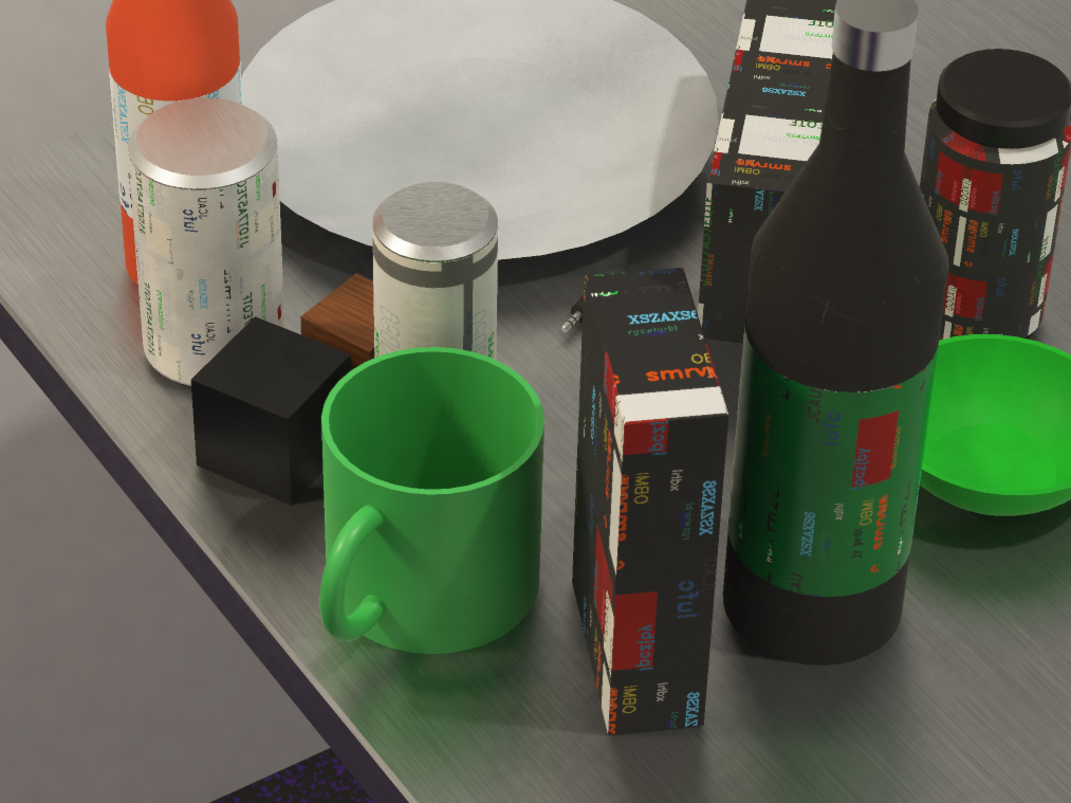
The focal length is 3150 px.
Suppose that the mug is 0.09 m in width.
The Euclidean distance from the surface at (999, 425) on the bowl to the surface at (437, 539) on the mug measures 0.3 m.
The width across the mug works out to 0.09 m.
